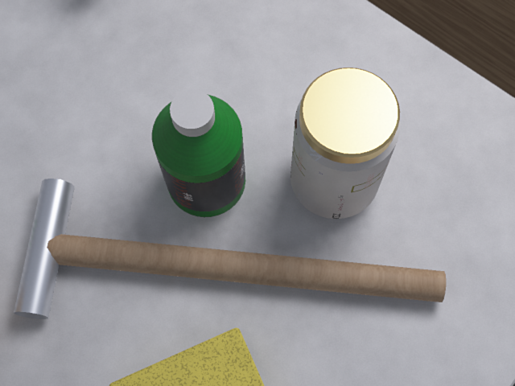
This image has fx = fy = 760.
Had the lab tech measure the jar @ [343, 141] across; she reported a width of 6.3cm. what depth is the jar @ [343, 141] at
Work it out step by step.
True size ≈ 6.3 cm (from the question)
Endpoints: (293, 139), (394, 147)
Apparent size = √((394 - 293)² + (147 - 139)²) = 101 px
Distance from the camera = focal length · true size / apparent size = 760 · 6.3 / 101 = 47.4 cm
